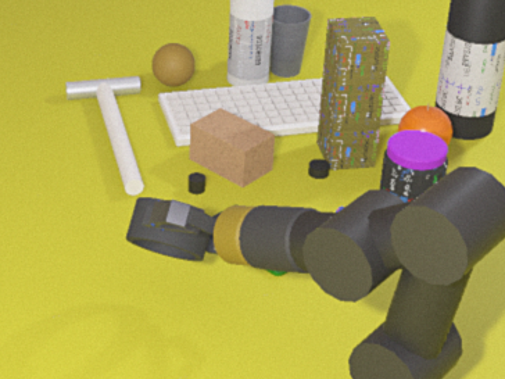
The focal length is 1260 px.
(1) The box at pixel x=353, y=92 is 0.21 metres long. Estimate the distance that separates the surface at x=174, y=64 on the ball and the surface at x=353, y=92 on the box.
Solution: It comes to 0.32 metres.
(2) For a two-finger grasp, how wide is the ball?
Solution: 0.06 metres
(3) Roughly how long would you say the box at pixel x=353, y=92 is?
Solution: According to the information above, 0.21 metres.
